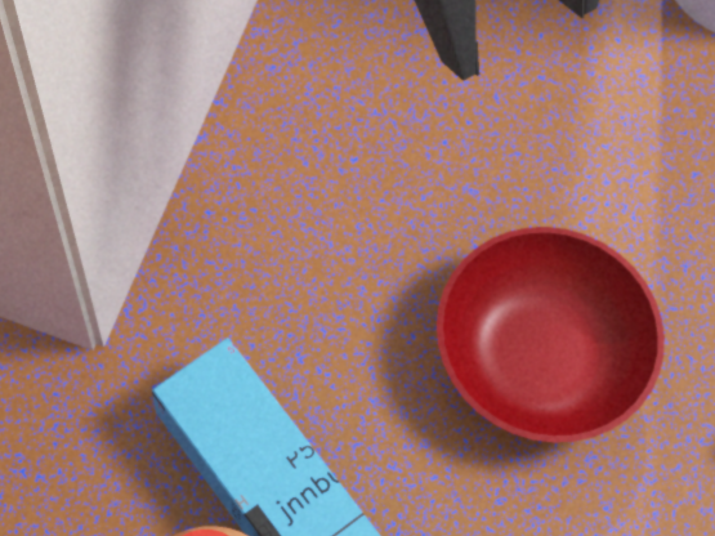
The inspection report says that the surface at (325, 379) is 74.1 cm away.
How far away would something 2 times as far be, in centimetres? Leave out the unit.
148.2
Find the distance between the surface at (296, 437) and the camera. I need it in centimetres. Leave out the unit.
69.3
